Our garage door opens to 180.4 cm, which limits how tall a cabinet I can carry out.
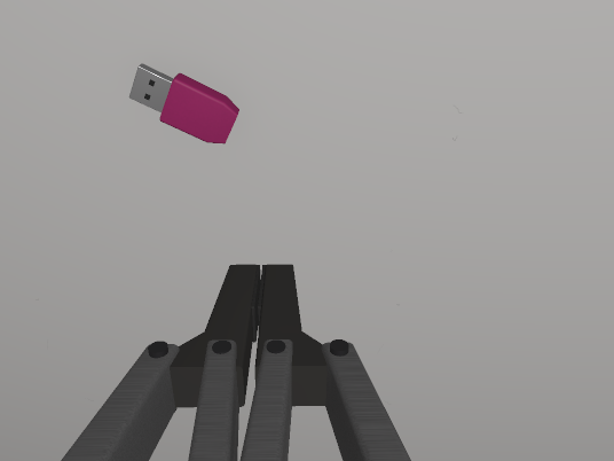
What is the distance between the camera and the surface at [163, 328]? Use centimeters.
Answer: Approximately 22.3 cm.
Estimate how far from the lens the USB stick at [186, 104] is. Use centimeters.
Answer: It's roughly 15.1 cm from the lens.
